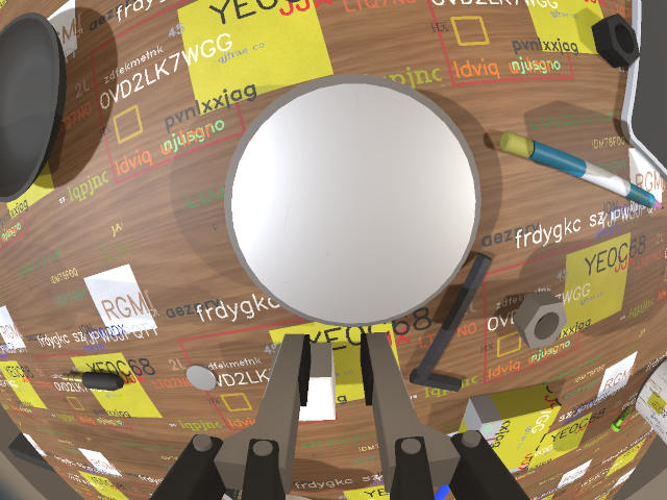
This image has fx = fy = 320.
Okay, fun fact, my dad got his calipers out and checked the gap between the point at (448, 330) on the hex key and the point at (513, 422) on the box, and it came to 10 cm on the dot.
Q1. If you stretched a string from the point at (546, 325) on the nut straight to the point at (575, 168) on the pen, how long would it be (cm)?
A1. Straight line: 11 cm.

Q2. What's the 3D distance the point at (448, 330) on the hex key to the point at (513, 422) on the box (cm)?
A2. No need to estimate: it's 10 cm.

